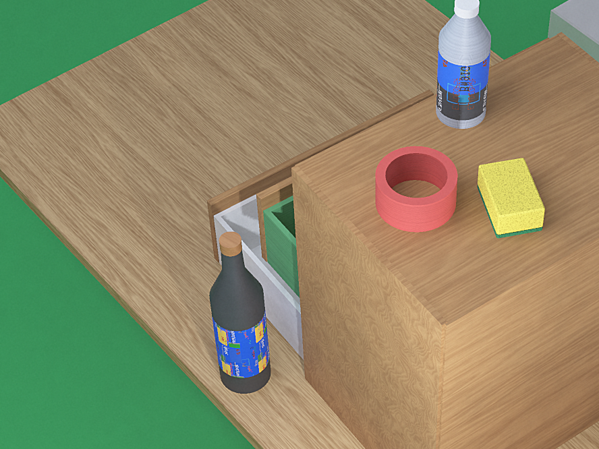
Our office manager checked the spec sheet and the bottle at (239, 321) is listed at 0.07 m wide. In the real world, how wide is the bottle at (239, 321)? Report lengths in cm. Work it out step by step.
Actual size ≈ 7.0 cm (your figure)
There's nothing to calculate: the width is 7.0 cm.
